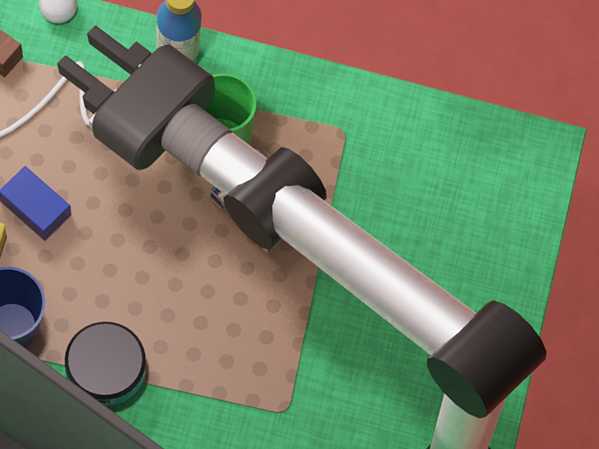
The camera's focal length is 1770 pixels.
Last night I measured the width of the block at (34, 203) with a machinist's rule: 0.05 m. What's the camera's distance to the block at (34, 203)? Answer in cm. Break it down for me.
Real size = 5.0 cm (your figure)
Opposite edges: (20, 218), (49, 187)
Size in pixels = √((49 - 20)² + (218 - 187)²) = 42 px
Distance = focal length × real size / size in pixels = 1770 × 5.0 / 42 = 210.7 cm
